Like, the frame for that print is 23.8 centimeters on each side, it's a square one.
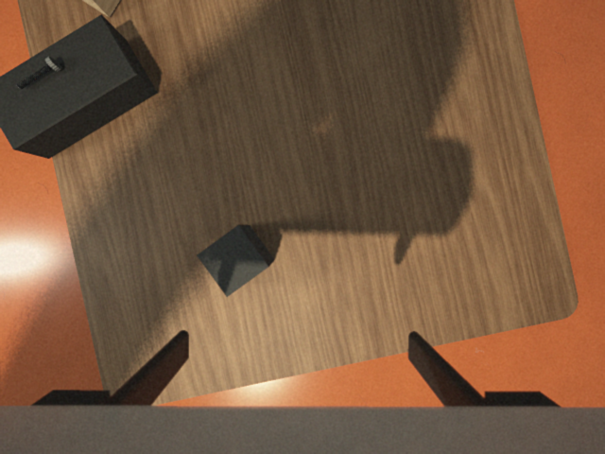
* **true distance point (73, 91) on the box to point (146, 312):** 14.6 centimeters
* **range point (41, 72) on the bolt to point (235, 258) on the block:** 15.8 centimeters
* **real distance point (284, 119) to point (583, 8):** 21.8 centimeters
